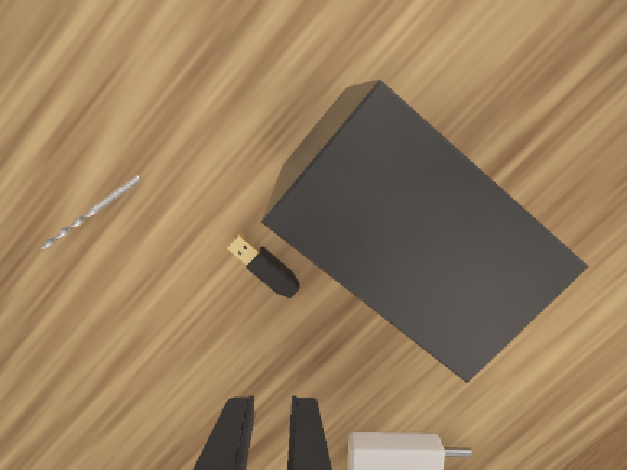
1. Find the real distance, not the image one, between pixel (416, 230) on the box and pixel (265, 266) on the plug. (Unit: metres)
0.104 metres.
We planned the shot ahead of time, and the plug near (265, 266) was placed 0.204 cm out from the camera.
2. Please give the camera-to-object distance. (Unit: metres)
Roughly 0.204 metres. The 0.204 cm figure must have the wrong number or unit.
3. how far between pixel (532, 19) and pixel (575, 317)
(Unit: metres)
0.139 metres.
